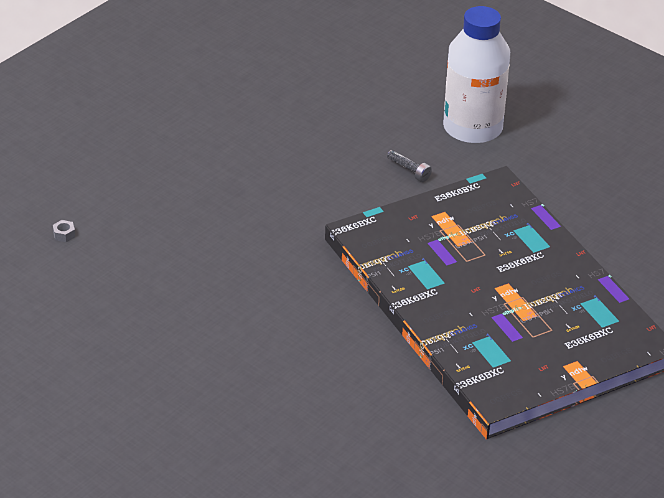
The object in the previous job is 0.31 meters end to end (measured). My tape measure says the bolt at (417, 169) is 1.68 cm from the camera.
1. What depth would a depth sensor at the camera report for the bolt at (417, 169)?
About 1.68 meters, going by the photo. Is 1.68 cm a typo?
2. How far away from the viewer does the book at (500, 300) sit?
Estimated at 1.56 meters.
